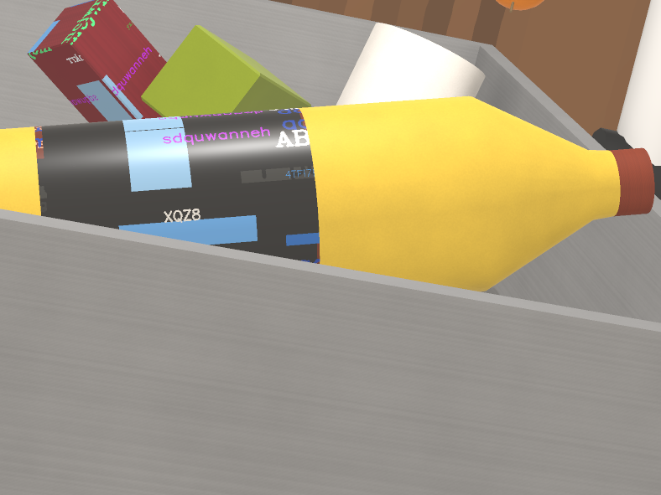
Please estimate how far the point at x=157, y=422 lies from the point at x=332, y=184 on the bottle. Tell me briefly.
Just about 14.5 cm.
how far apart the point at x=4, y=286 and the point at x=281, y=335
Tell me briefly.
My estimate is 10.4 cm.
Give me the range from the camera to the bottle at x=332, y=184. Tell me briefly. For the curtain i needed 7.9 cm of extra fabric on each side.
It's roughly 82.9 cm from the lens.
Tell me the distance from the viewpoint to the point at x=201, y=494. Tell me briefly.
Roughly 75.2 cm from the viewpoint.
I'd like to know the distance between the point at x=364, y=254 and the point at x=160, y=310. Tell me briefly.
That's roughly 13.6 cm.
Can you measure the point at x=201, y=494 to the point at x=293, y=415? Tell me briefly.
I'd say 4.7 cm.
